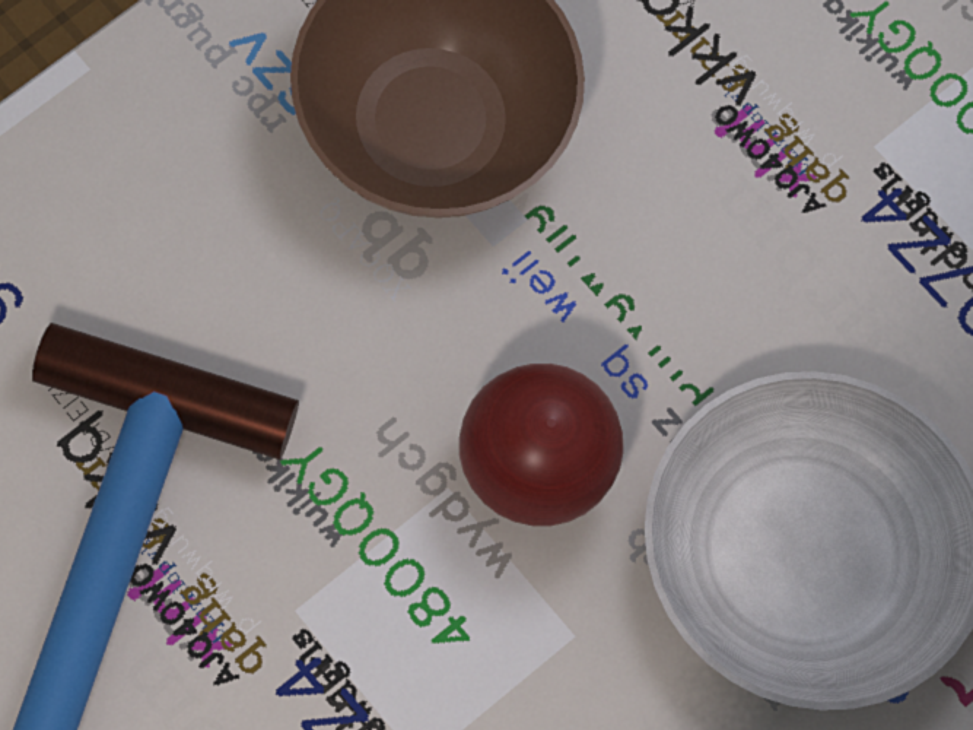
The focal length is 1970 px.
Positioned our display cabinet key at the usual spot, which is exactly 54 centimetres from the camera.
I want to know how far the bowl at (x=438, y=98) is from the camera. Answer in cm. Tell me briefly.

Roughly 87.4 centimetres from the viewpoint.

